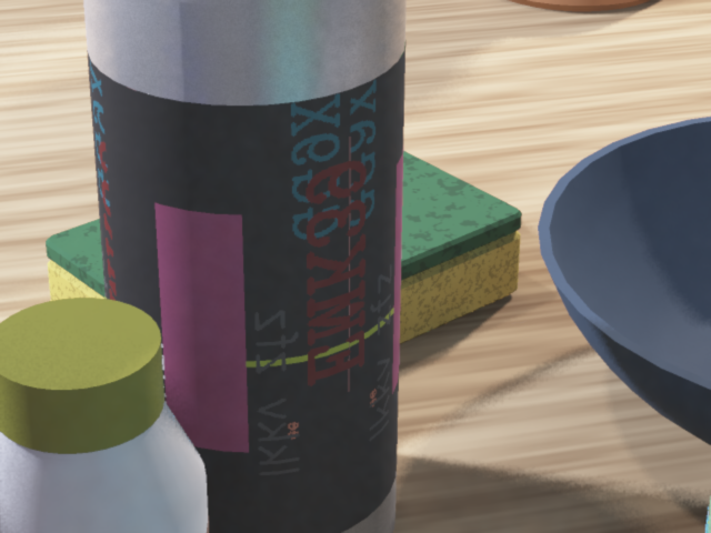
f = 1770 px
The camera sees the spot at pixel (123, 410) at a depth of 0.299 metres.
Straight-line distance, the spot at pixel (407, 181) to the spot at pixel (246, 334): 0.165 metres.
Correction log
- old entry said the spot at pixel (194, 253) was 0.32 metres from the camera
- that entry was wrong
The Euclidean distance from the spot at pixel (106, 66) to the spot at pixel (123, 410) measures 0.079 metres.
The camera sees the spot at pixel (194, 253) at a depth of 0.352 metres.
